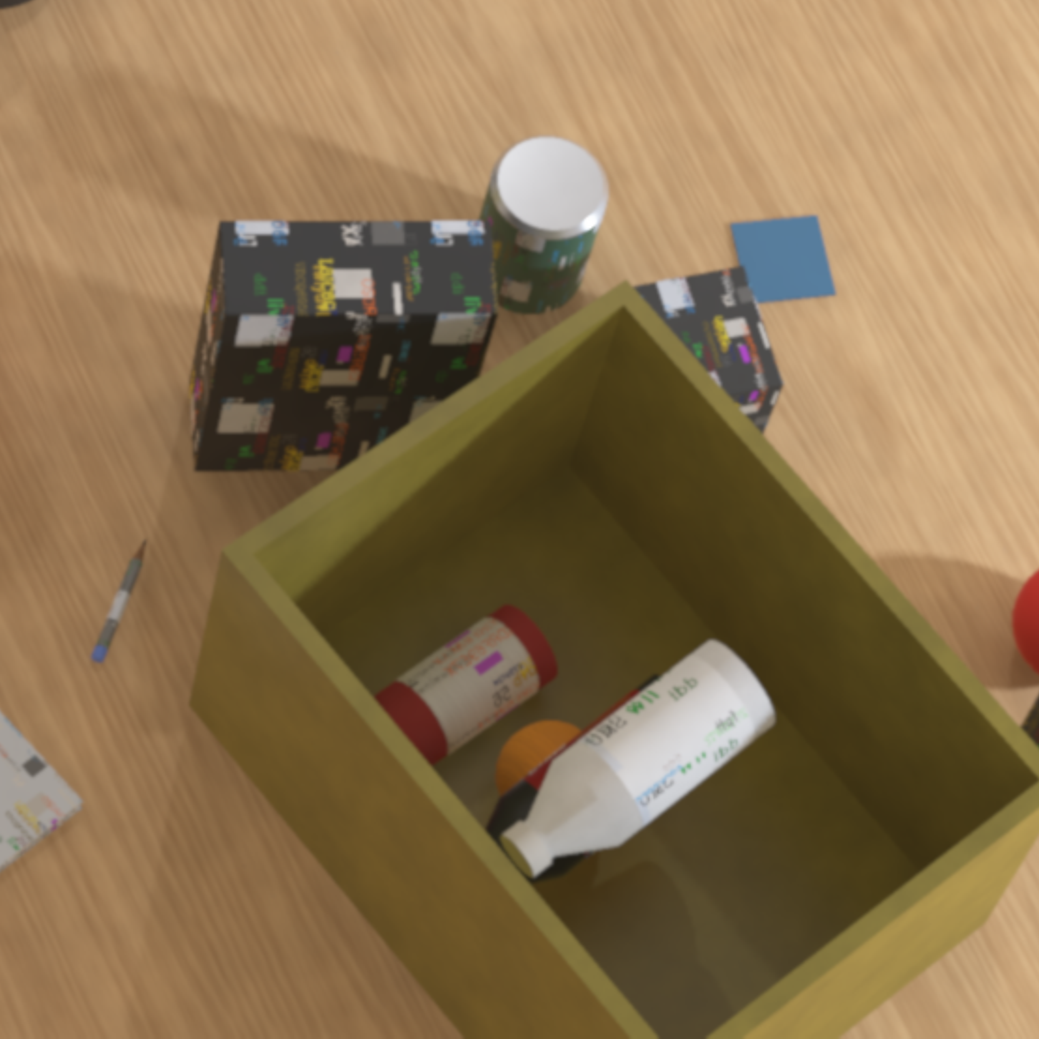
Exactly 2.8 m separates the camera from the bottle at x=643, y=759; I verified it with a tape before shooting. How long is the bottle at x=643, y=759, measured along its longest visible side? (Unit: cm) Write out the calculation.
Distance = 280.0 cm (given)
Opposite edges: (514, 858), (750, 674)
Span in pixels = √((750 − 514)² + (858 − 674)²) = 299 px
Focal length ≈ 4990 px
Physical span = distance × span in pixels / focal length = 280.0 × 299 / 4990 = 16.8 cm
